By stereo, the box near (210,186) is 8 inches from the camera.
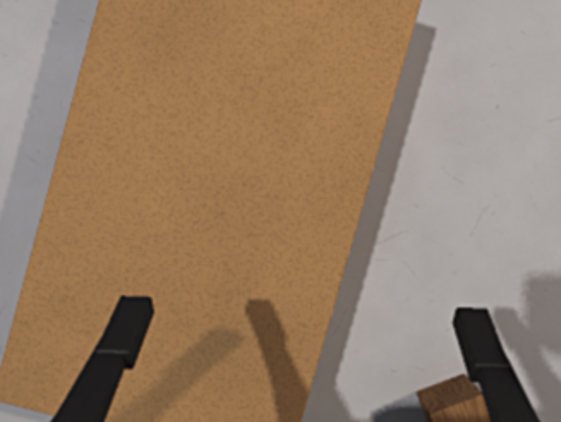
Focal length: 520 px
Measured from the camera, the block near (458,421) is 8 inches away.
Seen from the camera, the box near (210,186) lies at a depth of 8 inches.
